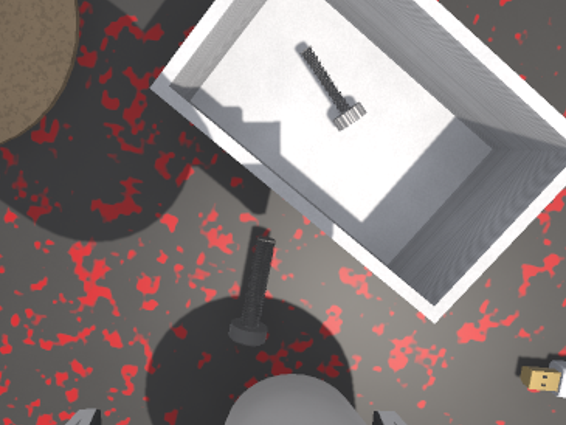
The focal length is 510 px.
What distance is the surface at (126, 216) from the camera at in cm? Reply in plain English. The camera is separated from the surface at (126, 216) by 20.2 cm.
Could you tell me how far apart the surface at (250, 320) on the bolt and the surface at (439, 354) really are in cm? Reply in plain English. The Euclidean distance from the surface at (250, 320) on the bolt to the surface at (439, 354) measures 8.3 cm.
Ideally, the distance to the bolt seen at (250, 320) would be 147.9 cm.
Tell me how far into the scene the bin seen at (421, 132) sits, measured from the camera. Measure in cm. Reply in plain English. The depth at the bin seen at (421, 132) is 20.3 cm.
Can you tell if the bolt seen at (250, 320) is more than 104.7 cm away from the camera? no
